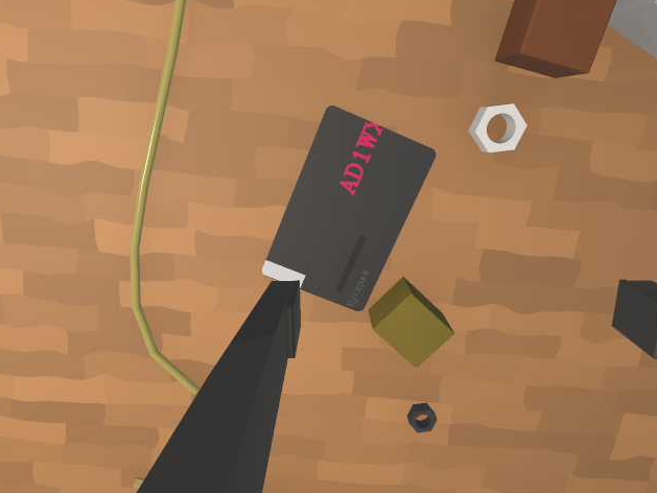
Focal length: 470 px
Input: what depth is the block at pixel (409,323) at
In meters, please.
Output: 0.21m.
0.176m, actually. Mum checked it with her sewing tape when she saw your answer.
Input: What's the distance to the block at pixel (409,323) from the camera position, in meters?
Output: 0.176m.
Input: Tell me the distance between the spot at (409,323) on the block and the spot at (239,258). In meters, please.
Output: 0.072m.
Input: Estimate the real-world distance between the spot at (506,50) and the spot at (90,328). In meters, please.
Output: 0.193m.
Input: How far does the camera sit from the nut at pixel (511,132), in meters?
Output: 0.171m.
